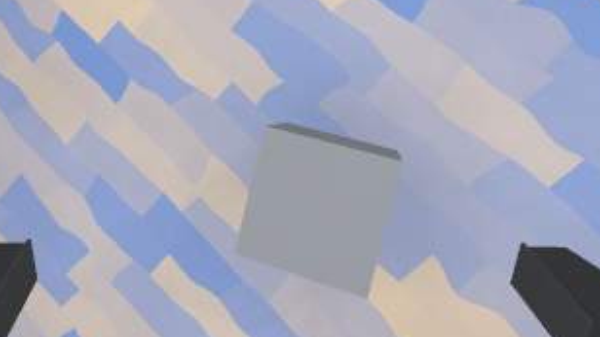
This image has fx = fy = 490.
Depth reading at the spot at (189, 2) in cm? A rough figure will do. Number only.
16
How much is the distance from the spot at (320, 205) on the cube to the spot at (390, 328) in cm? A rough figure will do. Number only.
6
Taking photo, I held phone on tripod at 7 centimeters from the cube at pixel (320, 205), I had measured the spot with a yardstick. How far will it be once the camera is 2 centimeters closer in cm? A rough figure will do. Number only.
5
